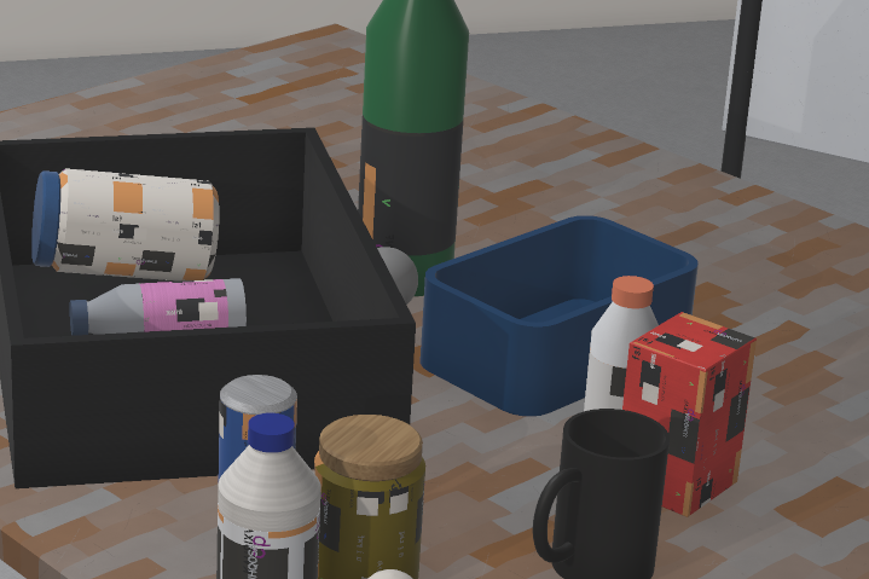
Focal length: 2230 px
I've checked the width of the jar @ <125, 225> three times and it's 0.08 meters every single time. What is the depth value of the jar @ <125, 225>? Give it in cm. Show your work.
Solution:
Real size ≈ 8.0 cm (from the question)
Edges: (121, 275), (130, 174)
Size in pixels = √((130 − 121)² + (275 − 174)²) = 101 px
Depth = focal length × real size ÷ size in pixels = 2230 × 8.0 ÷ 101 = 176.6 cm
